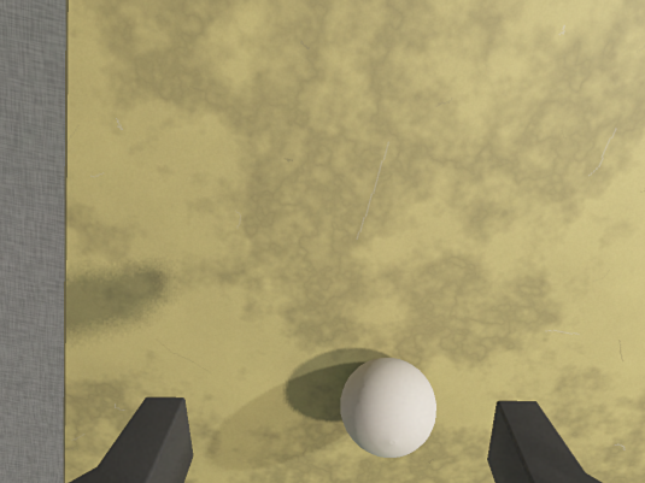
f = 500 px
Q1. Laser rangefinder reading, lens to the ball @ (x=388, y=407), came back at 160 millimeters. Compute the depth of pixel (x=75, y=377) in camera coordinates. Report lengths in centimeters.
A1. 19.6

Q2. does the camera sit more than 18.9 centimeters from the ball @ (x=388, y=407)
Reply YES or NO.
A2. NO.

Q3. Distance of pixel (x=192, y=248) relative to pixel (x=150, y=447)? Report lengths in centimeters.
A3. 10.8

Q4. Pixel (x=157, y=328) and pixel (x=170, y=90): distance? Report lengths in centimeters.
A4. 8.7

